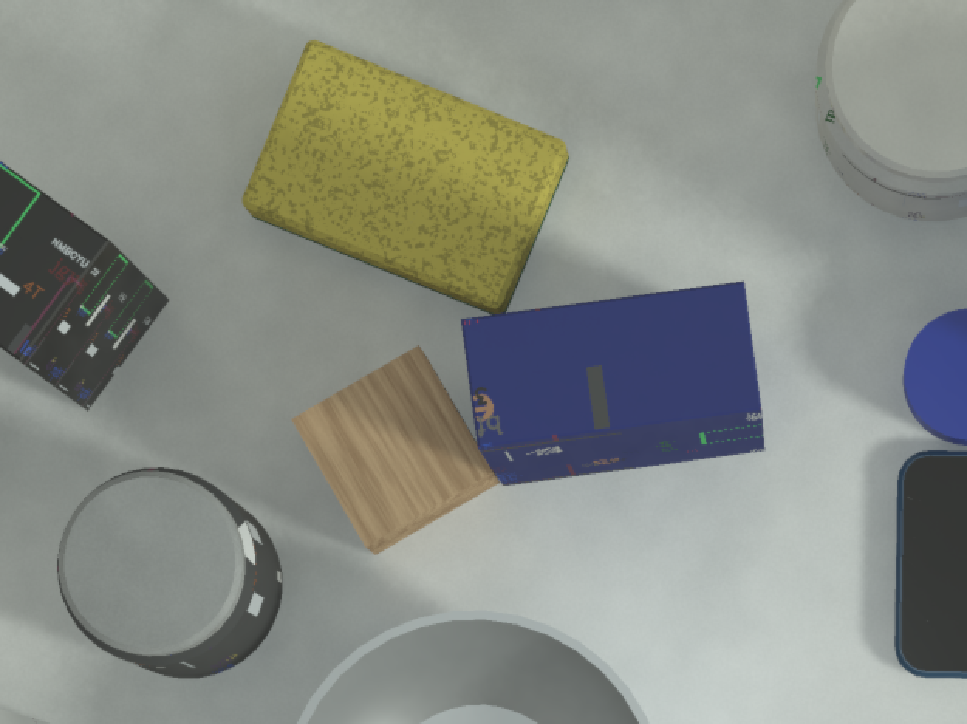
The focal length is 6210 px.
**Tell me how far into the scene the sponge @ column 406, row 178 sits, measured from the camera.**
6.6 ft

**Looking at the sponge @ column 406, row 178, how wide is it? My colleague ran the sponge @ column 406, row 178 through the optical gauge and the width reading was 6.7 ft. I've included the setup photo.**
About 0.2 ft, going by the photo. Is 6.7 ft a typo?

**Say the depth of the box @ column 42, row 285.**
6.1 ft

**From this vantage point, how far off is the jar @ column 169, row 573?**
6.3 ft

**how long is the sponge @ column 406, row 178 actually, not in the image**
0.3 ft

